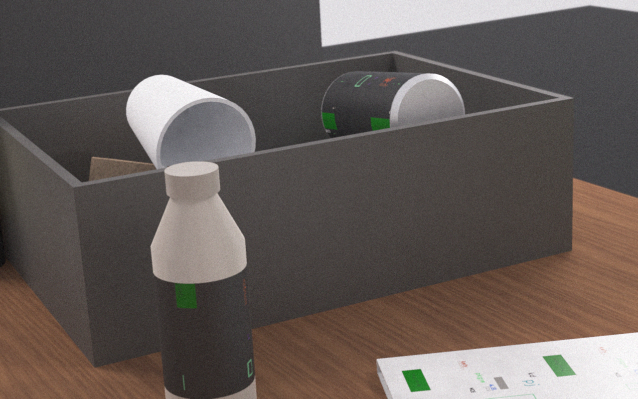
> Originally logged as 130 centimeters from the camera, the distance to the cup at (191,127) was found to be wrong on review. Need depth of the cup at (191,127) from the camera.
93.2 centimeters
